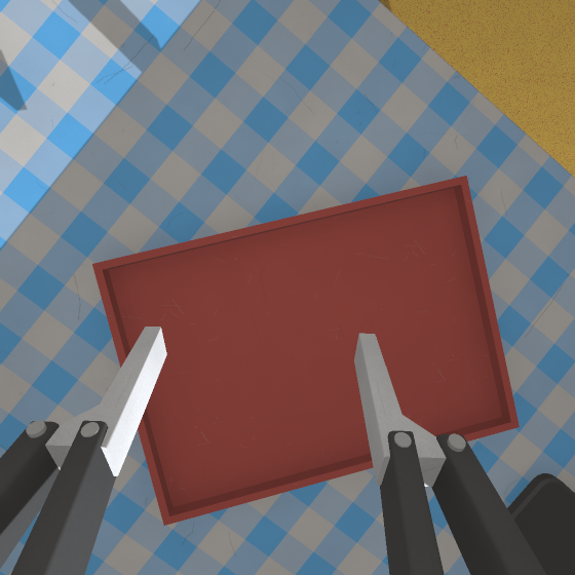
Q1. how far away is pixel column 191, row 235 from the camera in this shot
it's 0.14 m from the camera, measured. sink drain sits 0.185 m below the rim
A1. 0.14 m

